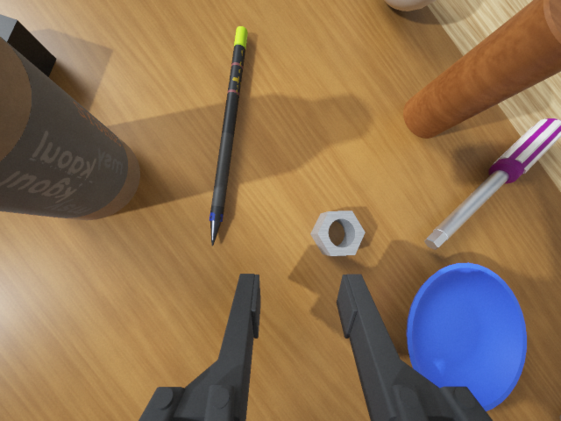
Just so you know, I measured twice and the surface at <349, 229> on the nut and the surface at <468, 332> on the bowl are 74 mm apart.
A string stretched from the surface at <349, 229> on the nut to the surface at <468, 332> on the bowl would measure 74 mm.
